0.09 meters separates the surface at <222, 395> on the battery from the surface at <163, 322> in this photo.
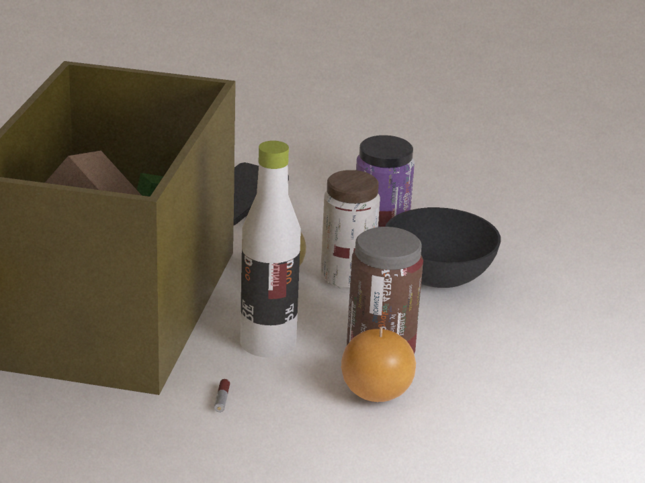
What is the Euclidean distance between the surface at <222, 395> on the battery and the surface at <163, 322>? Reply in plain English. 0.09 meters, as you mentioned.
